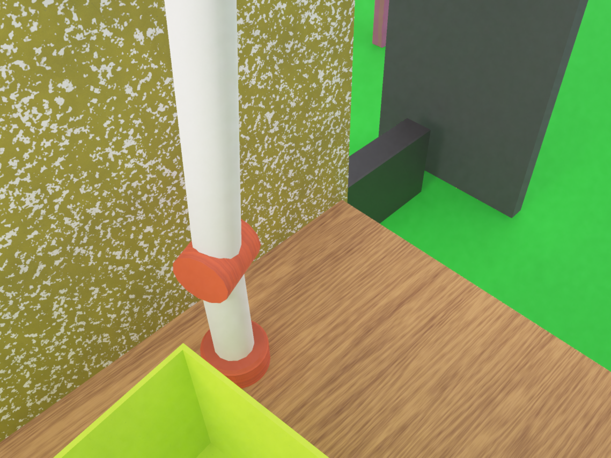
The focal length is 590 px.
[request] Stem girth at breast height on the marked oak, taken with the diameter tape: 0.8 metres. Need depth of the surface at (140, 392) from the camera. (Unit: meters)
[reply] I'd estimate 0.459 metres.
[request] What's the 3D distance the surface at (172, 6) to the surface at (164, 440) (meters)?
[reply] I get 0.364 metres.
